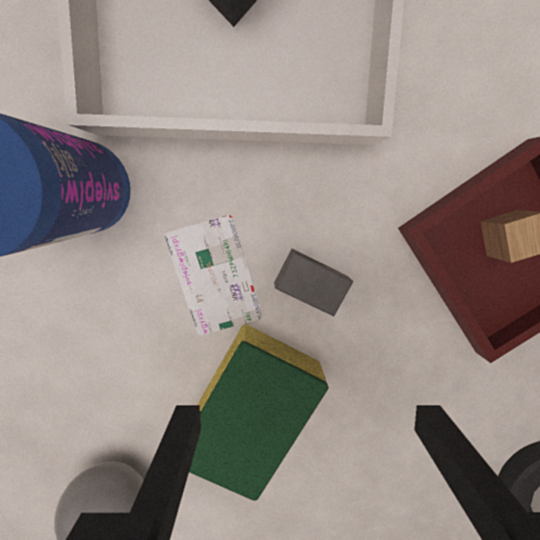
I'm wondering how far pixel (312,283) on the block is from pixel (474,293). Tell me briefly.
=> Just about 13.5 centimeters.
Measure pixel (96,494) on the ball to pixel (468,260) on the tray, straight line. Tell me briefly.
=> I get 32.9 centimeters.
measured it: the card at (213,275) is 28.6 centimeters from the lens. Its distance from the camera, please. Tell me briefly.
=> I'll go with the given 28.6 centimeters.
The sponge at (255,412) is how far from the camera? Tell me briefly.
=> The camera is 26.8 centimeters from the sponge at (255,412).
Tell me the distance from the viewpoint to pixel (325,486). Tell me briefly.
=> The depth is 33.1 centimeters.
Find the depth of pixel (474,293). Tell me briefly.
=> The camera is 29.4 centimeters from pixel (474,293).
